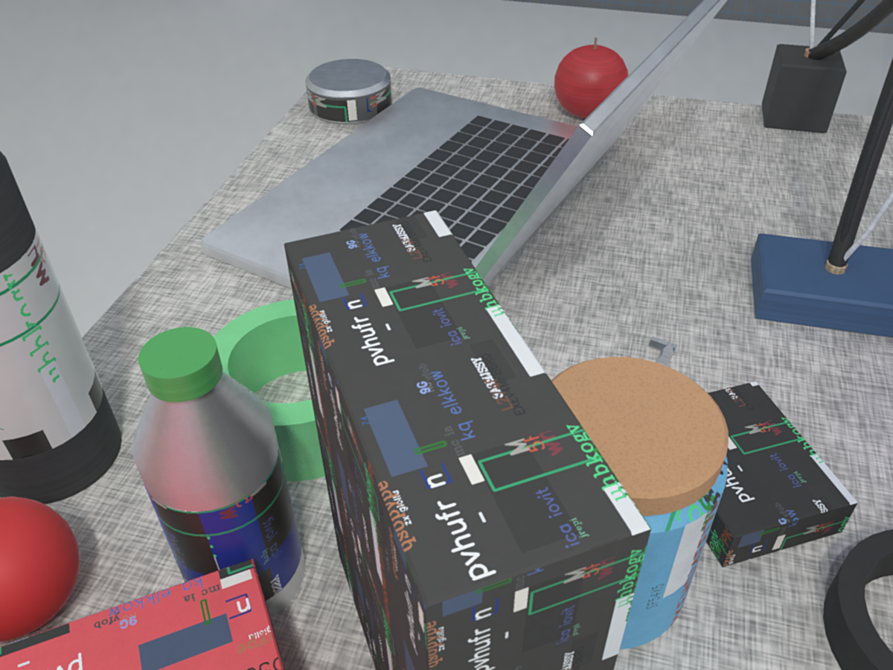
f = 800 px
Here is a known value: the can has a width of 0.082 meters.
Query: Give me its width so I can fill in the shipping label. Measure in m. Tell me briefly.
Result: 0.082 meters wide.
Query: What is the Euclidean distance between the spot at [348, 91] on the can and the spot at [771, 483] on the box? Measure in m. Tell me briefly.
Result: 0.536 meters
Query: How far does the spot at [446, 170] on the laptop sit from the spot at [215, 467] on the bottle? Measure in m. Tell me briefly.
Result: It comes to 0.432 meters.
